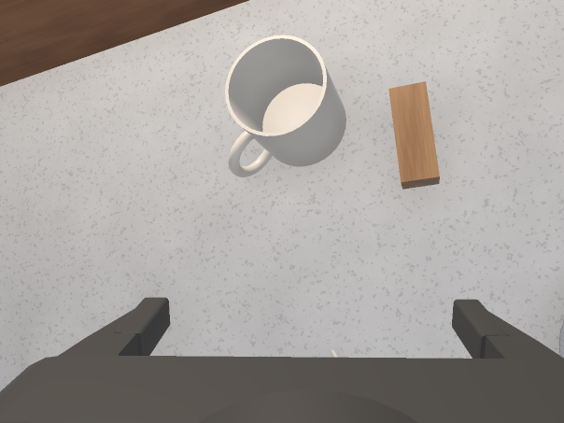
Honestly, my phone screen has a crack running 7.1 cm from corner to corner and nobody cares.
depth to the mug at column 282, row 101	50.9 cm.
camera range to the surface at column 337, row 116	45.1 cm.
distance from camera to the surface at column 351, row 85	49.4 cm.
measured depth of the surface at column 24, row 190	59.1 cm.
